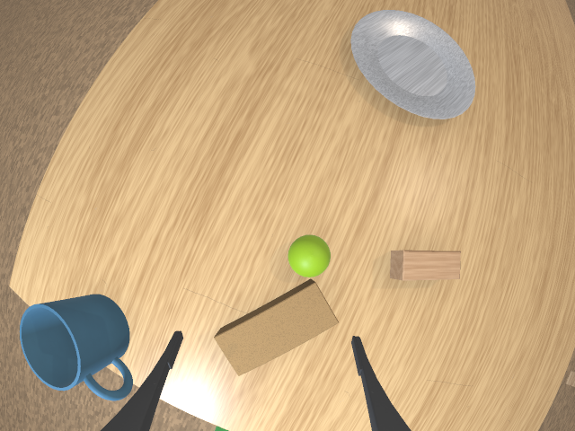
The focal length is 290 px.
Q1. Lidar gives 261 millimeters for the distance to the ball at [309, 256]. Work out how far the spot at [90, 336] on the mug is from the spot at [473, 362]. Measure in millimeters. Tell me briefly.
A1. Straight line: 442 mm.

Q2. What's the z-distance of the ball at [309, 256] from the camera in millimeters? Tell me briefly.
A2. 261 mm, going by the figure you gave.

